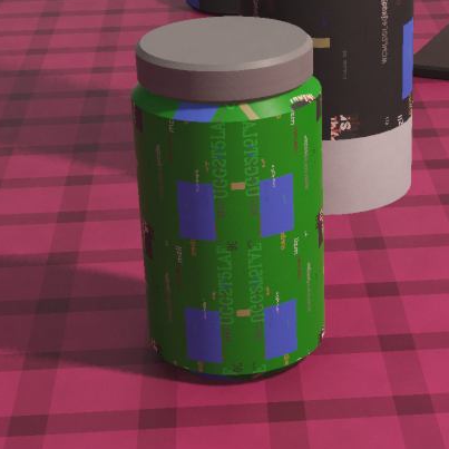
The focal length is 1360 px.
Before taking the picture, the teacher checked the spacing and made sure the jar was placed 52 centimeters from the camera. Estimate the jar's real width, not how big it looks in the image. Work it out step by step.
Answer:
Distance from the camera ≈ 52.0 cm (your figure)
Opposite edges: (140, 199), (322, 196)
Size in the image = √((322 - 140)² + (199 - 196)²) = 182 px
Real size = distance from the camera × size in the image / focal length = 52.0 × 182 / 1360 = 7.0 cm
